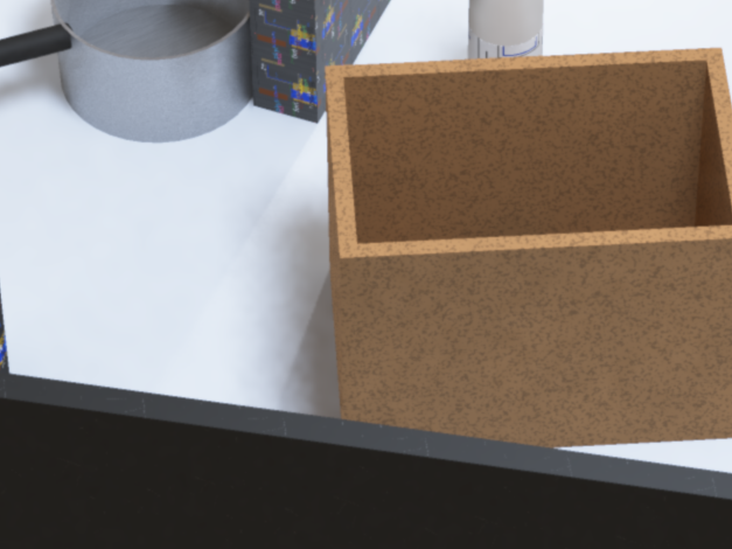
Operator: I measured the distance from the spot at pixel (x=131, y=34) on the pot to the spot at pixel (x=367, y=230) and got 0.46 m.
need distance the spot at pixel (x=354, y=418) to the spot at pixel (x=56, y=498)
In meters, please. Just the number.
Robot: 0.79
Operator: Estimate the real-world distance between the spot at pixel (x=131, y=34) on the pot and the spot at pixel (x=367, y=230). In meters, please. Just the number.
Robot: 0.46
